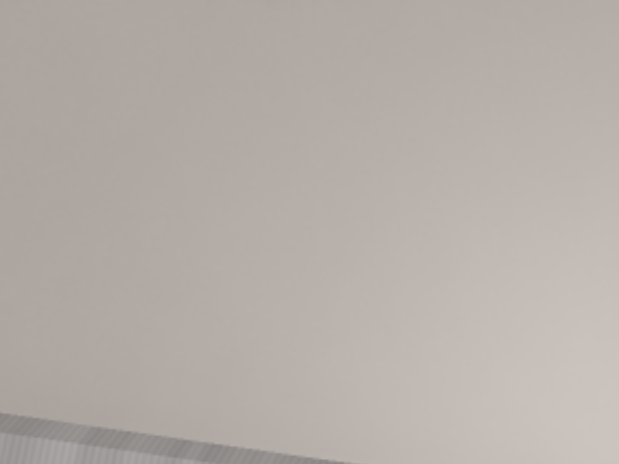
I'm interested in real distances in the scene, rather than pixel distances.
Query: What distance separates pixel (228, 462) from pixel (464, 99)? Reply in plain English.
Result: Roughly 5cm in a straight line.
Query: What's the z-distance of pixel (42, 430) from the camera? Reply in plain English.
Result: The camera is 20cm from pixel (42, 430).
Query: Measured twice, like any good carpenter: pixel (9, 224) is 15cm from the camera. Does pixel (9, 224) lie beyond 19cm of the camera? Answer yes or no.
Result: no
